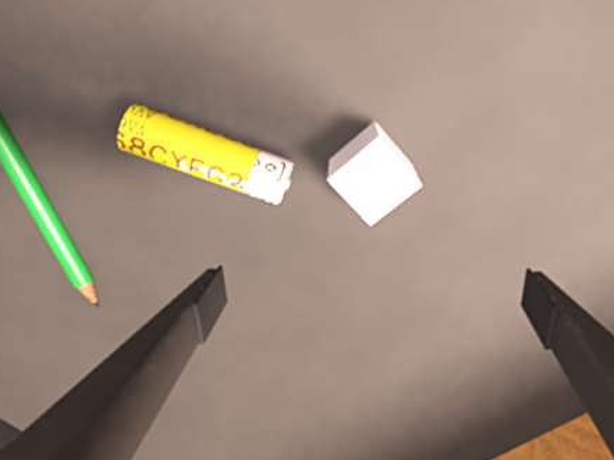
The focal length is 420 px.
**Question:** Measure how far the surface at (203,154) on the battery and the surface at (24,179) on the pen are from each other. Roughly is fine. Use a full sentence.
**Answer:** The direct distance between the surface at (203,154) on the battery and the surface at (24,179) on the pen works out to 9 cm.

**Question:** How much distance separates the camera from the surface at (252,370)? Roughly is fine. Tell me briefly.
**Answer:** The surface at (252,370) sits 26 cm from the camera.

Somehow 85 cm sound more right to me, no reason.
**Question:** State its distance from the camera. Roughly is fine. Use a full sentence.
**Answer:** The z-distance from the camera to the surface at (252,370) is 26 cm.

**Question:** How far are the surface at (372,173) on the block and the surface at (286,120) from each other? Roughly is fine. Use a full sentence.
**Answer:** A string stretched from the surface at (372,173) on the block to the surface at (286,120) would measure 5 cm.

